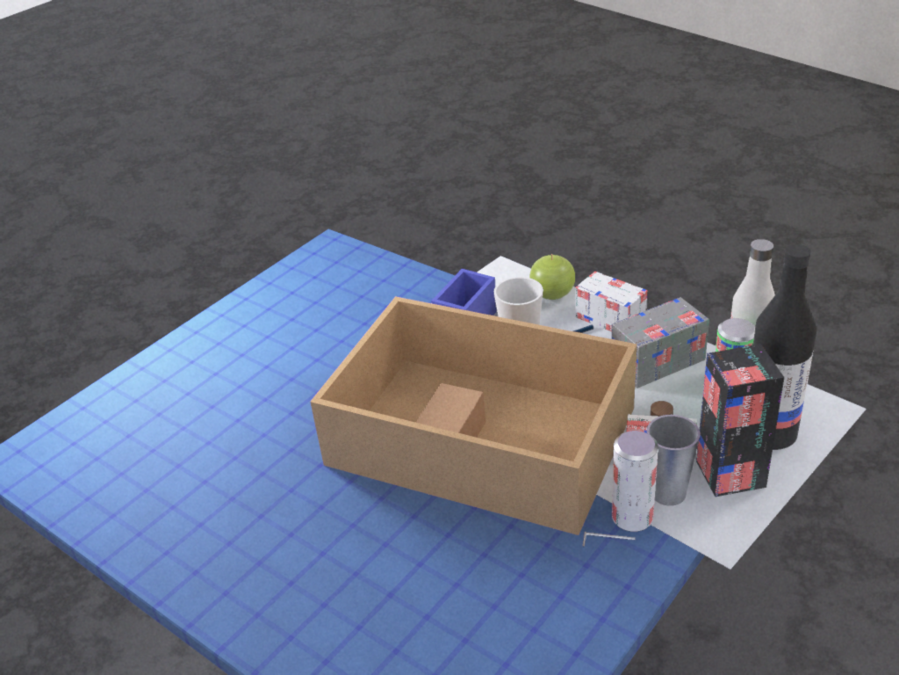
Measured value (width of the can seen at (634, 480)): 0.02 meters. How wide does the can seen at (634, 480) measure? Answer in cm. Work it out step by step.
Real span = 2.0 cm (as stated)
There's nothing to calculate: the width is 2.0 cm.
